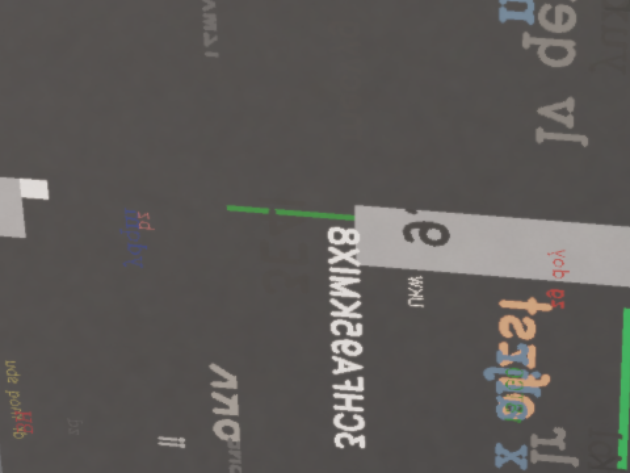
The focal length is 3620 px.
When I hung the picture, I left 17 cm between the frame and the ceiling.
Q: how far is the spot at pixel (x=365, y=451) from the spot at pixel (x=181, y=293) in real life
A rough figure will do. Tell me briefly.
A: About 5 cm apart.
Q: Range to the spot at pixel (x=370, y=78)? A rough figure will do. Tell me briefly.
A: Maybe 66 cm.
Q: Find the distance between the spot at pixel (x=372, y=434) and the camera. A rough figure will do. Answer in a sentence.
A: Its depth is about 72 cm.
